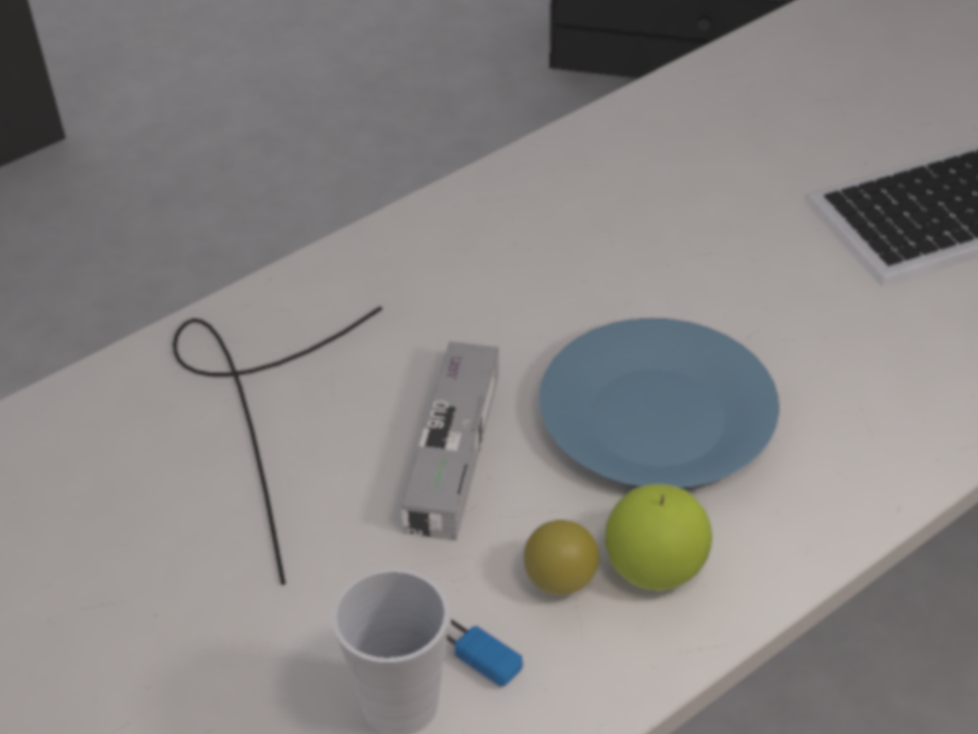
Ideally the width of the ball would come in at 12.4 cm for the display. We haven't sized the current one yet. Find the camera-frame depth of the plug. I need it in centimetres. 107.5 cm
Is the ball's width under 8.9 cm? yes
